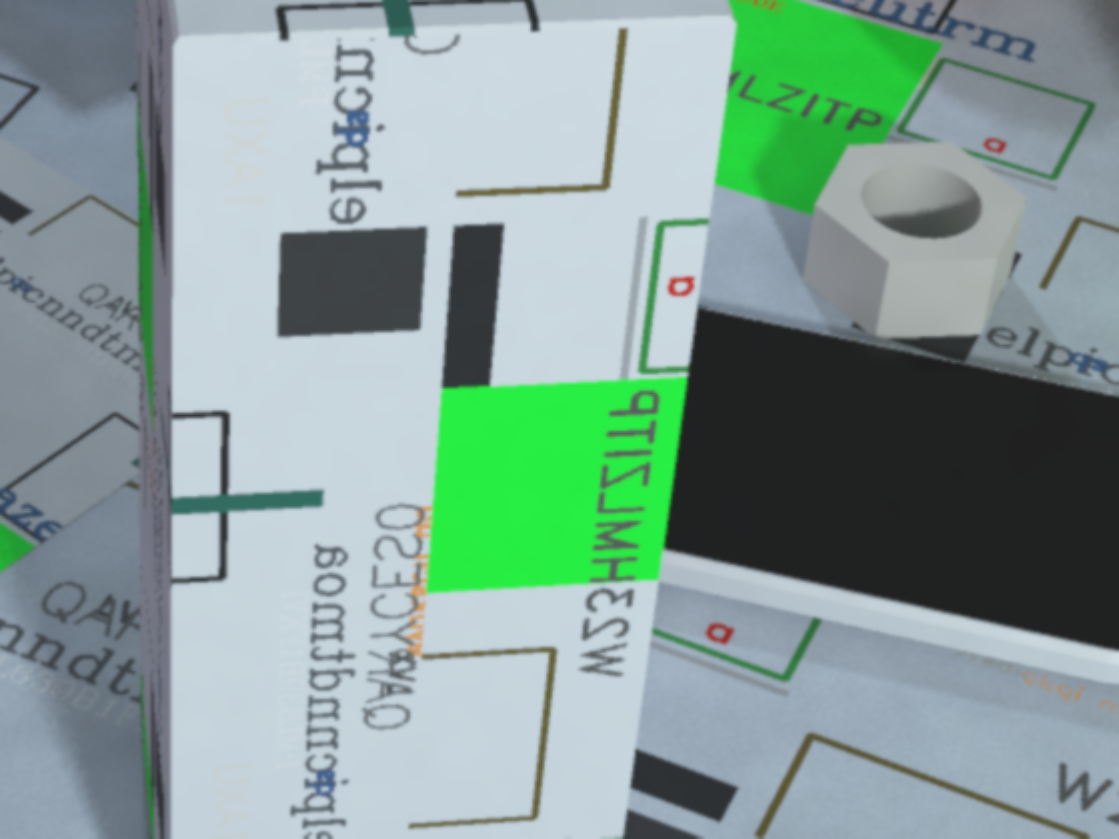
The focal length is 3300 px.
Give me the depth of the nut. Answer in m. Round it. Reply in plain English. The depth is 0.67 m.
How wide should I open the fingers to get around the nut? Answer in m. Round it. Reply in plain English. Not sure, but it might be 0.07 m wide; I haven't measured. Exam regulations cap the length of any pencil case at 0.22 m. Close to 0.04 m.
